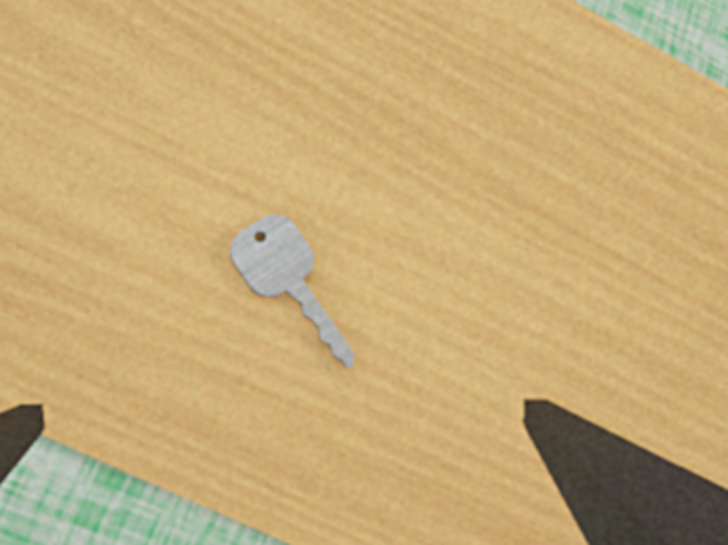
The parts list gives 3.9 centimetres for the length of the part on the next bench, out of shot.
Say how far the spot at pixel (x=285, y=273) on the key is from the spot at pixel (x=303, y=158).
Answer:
approx 4.1 centimetres
